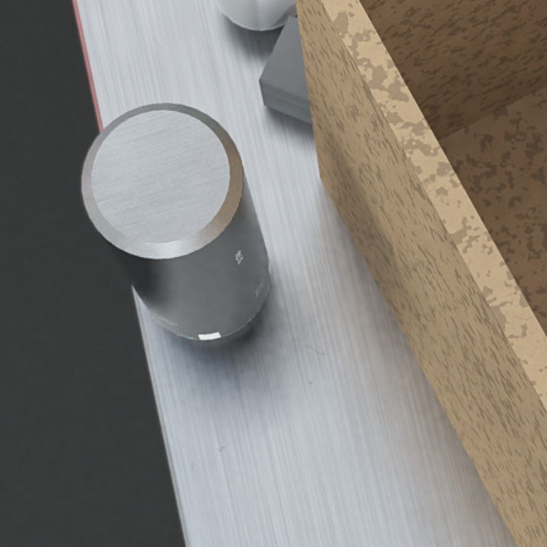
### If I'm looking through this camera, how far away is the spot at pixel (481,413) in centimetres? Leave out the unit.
55.4

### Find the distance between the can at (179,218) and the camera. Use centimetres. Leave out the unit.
54

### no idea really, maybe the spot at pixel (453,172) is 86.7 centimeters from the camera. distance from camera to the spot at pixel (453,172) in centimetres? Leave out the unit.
44.8

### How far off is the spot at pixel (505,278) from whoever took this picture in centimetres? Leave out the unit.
44

